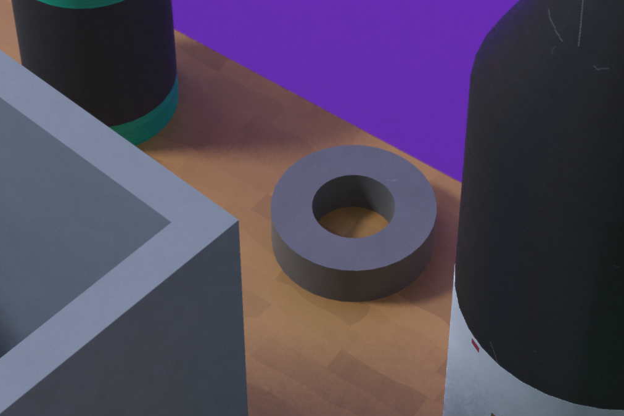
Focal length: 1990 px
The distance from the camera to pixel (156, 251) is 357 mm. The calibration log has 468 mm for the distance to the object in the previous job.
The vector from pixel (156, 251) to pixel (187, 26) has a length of 632 mm.
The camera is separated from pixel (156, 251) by 357 mm.
